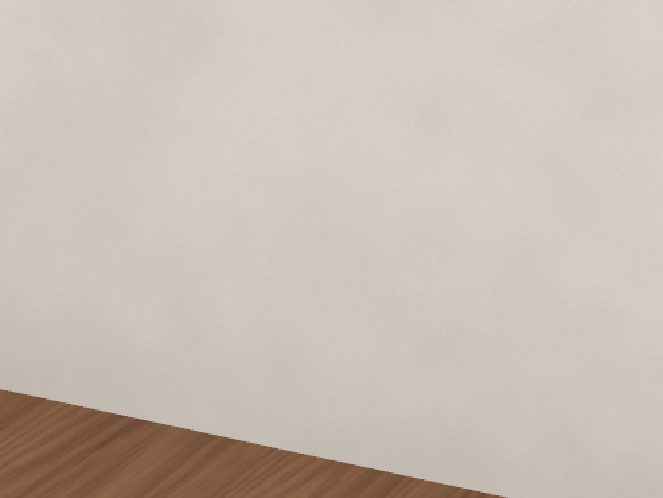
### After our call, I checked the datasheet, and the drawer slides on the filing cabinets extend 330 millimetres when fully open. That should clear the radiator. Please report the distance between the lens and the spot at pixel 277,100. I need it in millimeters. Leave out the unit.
528

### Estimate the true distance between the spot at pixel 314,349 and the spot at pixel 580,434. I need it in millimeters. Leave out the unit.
76

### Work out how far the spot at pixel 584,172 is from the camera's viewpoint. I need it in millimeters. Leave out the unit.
500

